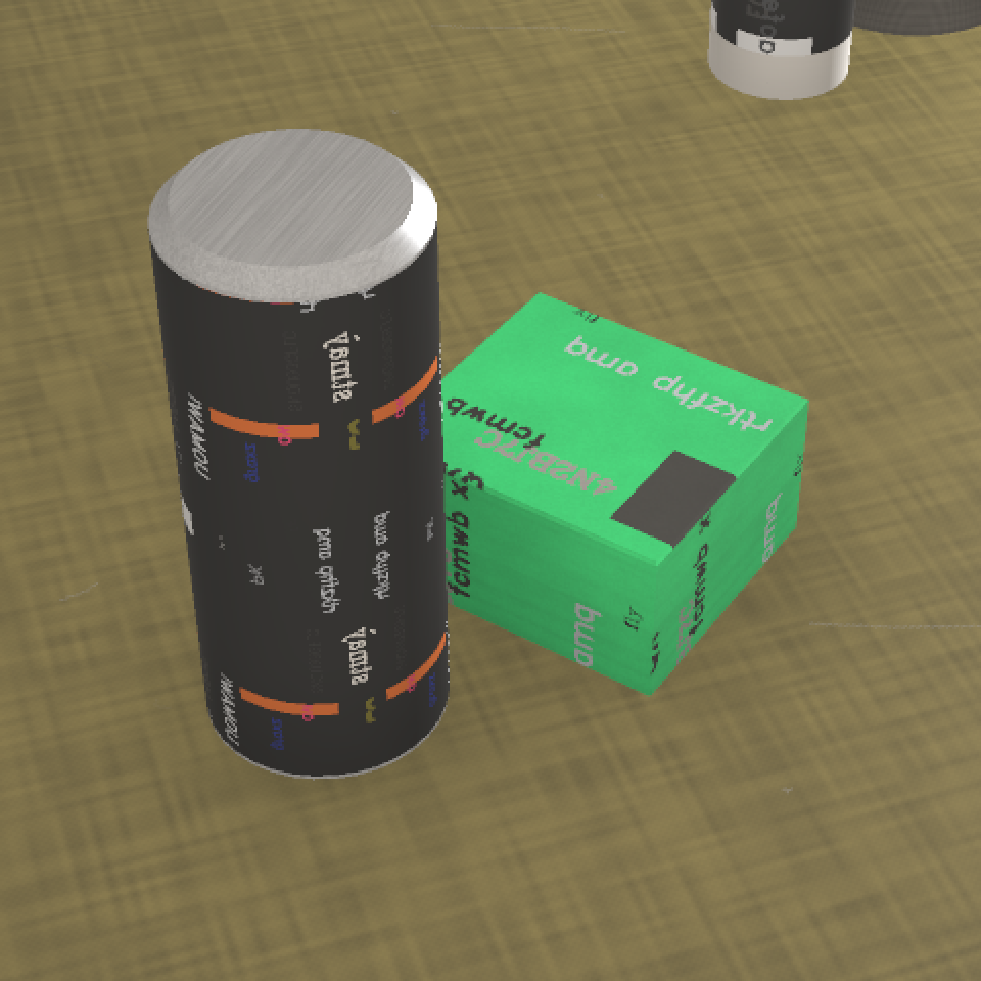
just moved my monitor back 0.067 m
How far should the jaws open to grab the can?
approx. 0.051 m

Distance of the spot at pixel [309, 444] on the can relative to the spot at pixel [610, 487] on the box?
approx. 0.096 m

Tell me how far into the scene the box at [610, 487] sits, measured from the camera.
approx. 0.524 m

